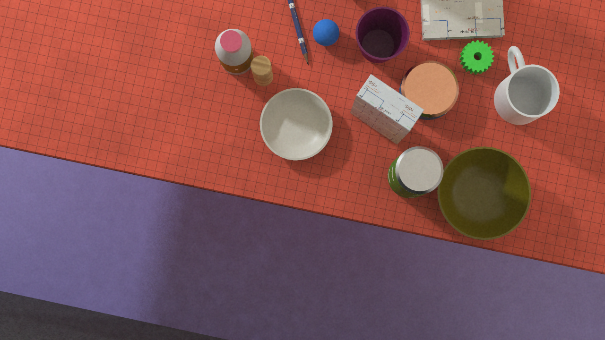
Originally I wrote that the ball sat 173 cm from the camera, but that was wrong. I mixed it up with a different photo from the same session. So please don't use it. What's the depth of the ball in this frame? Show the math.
True size ≈ 3.8 cm
Endpoints: (313, 32), (339, 32)
Size in the image = 339 - 313 = 26 px
Focal length ≈ 920 px
Distance from the camera = focal length × true size / size in the image = 920 × 3.8 / 26 = 134.5 cm
